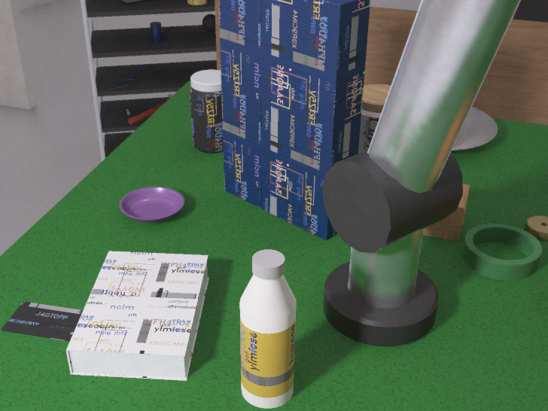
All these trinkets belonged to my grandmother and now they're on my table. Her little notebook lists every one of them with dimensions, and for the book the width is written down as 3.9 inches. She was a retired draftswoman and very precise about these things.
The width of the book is 3.9 inches.
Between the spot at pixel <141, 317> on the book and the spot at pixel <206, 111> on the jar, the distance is 13.9 inches.
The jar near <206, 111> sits 35.3 inches from the camera.
